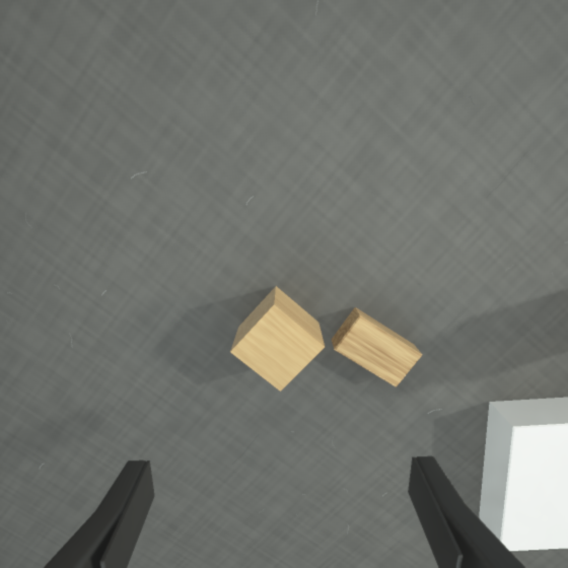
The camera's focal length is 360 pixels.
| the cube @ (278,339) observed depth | 20.8 cm |
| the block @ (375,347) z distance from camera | 23.2 cm |
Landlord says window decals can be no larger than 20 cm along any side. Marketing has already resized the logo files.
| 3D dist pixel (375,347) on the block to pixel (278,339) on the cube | 6.8 cm |
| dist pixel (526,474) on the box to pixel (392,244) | 18.1 cm |
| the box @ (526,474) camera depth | 24.3 cm |
